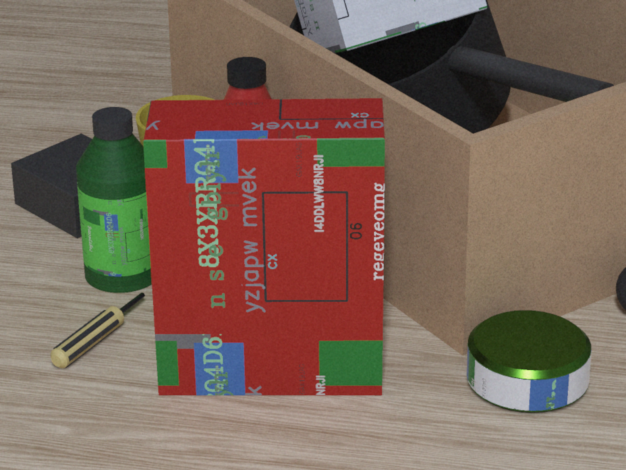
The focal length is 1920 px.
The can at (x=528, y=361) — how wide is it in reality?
0.08 meters

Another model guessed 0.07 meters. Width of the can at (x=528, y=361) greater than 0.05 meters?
yes

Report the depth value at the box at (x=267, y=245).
1.29 meters

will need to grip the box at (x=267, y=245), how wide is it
0.16 meters

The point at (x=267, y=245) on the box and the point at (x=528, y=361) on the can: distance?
0.2 meters

